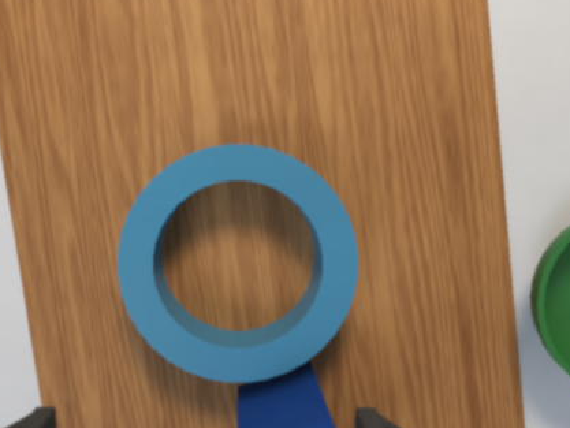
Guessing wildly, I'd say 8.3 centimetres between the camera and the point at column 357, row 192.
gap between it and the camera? 24.1 centimetres
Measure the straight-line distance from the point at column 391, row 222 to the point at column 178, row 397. 13.9 centimetres
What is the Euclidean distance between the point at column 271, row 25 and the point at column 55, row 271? 16 centimetres
